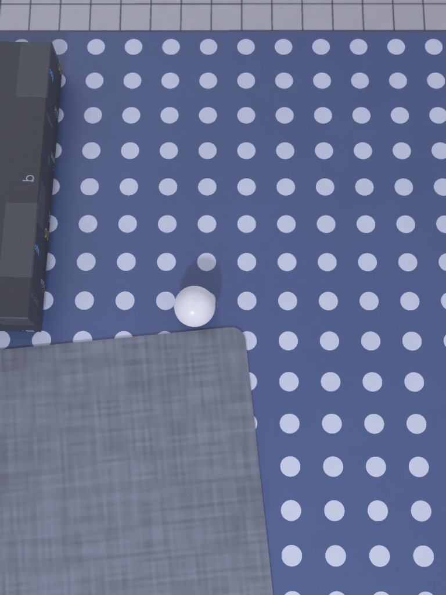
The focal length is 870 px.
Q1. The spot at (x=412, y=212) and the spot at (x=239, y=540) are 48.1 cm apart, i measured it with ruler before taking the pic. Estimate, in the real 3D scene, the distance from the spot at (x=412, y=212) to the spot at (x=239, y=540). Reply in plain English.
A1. According to the information above, 48.1 cm.

